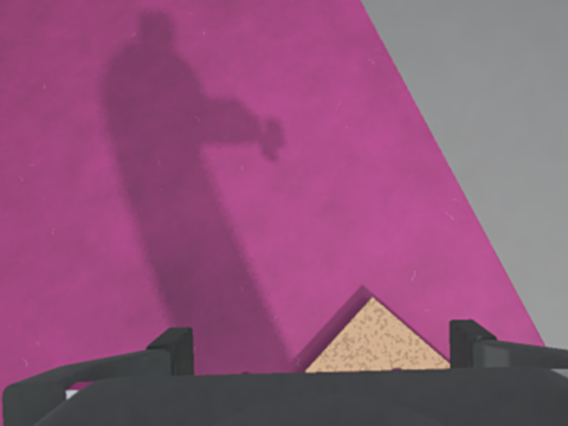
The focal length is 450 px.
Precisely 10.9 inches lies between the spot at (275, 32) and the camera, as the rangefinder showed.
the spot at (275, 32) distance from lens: 10.9 inches
